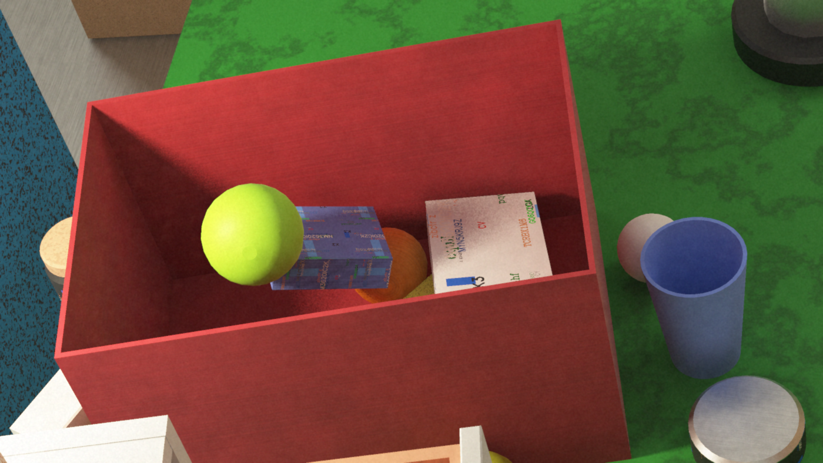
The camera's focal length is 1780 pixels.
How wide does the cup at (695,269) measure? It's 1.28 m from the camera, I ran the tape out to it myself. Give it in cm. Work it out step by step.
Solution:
Distance from the camera = 128.0 cm, as given
Opposite edges: (650, 294), (743, 300)
Size in pixels = sqrt((743 - 650)**2 + (300 - 294)**2) = 93 px
Actual size = distance from the camera * size in pixels / focal length = 128.0 * 93 / 1780 = 6.7 cm
